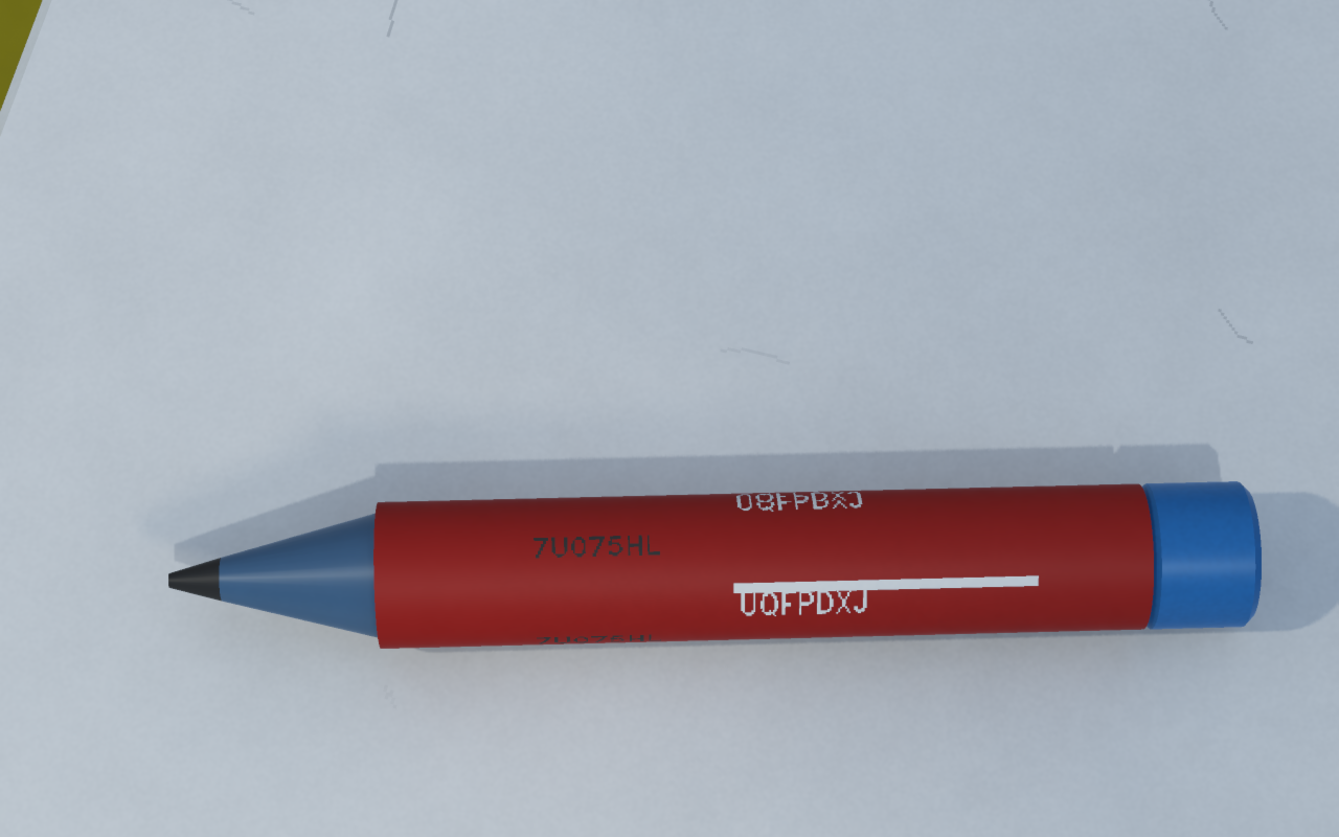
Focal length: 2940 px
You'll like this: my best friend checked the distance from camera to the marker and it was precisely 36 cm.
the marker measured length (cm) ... 14
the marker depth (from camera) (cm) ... 36
